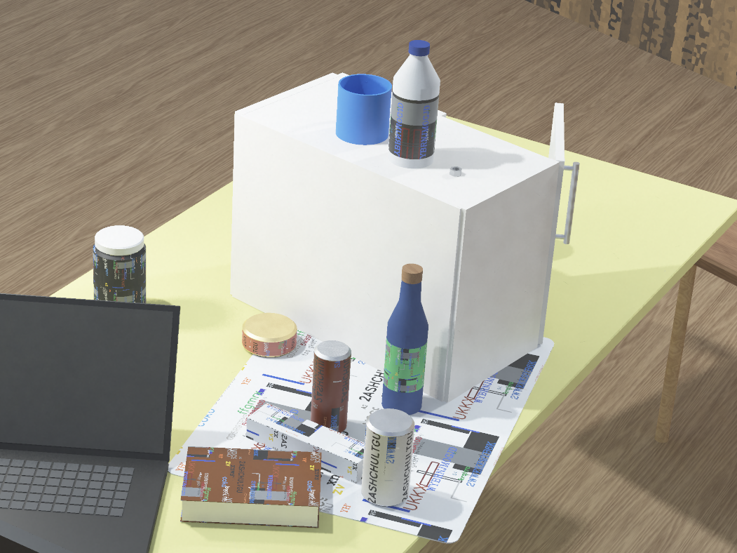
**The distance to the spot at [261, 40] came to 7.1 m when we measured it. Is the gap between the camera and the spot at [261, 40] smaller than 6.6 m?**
No.

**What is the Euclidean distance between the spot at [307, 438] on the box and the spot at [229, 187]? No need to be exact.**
Around 1.1 m.

